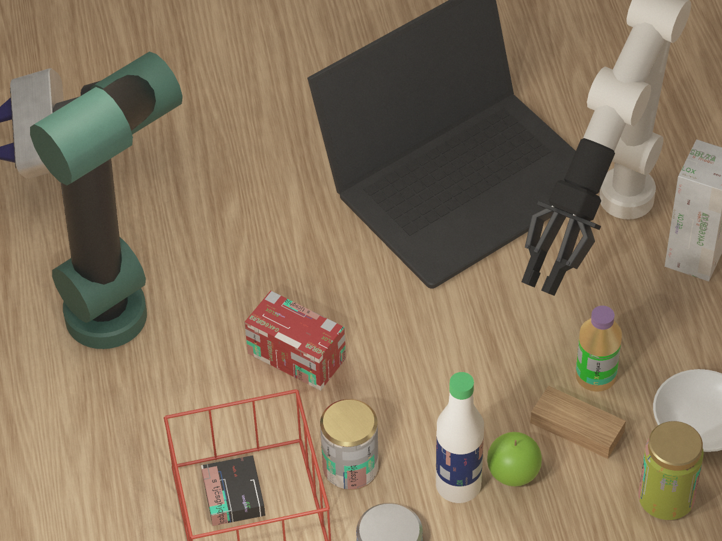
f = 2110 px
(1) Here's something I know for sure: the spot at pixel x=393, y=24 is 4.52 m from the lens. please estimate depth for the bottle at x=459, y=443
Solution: ~3.62 m
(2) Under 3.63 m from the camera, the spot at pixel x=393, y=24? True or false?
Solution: False
